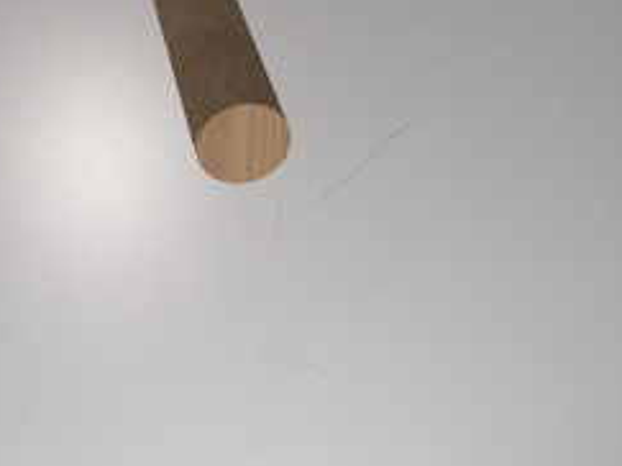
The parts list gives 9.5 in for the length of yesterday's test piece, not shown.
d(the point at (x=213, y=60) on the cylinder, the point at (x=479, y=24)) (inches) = 4.9
